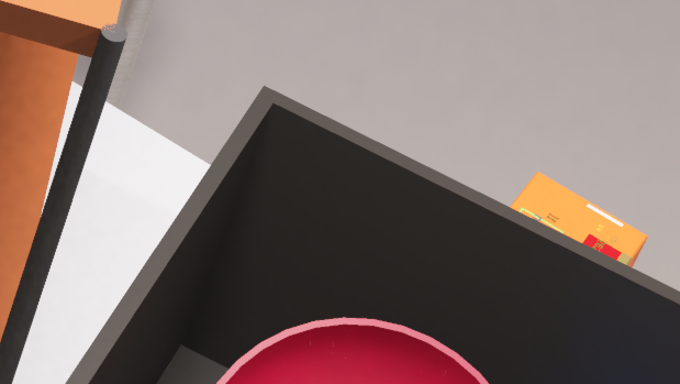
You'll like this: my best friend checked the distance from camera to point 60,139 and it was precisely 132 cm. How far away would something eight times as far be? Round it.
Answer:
1056 cm.
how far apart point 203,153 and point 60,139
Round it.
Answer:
109 cm.
